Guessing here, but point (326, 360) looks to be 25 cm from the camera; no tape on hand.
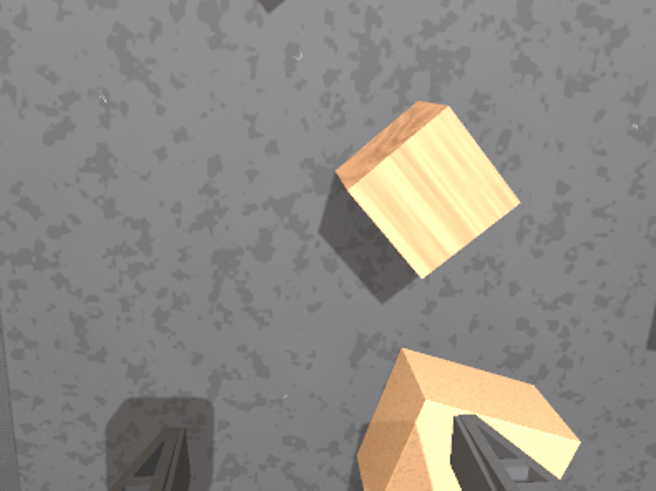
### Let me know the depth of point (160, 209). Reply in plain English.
Roughly 21.5 cm from the viewpoint.

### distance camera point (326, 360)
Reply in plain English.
About 23.9 cm from the camera.

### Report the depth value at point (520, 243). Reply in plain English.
Depth: 23.1 cm.

